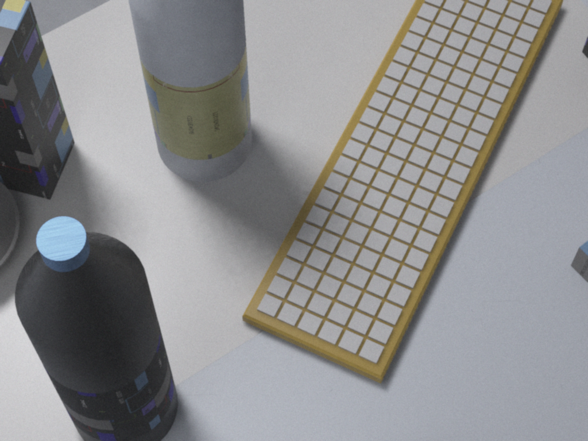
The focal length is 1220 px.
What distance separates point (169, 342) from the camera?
I'd estimate 1040 mm.
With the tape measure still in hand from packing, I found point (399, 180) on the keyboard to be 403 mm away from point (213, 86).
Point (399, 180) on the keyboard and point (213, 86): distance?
Straight line: 403 mm.
